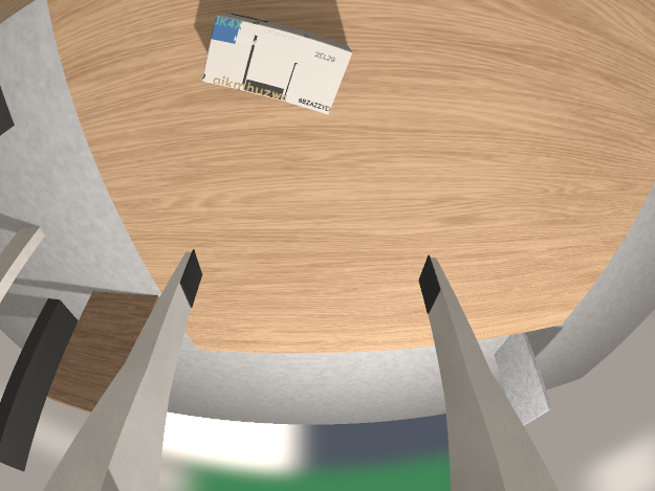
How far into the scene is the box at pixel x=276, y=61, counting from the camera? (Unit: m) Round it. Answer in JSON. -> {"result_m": 0.25}
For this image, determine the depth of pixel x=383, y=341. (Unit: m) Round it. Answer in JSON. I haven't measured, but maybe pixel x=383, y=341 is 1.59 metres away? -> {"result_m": 0.7}
